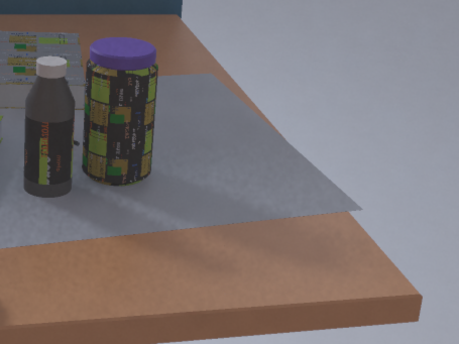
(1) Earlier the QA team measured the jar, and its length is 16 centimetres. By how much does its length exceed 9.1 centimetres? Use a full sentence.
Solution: That comes to 6.9 centimetres.
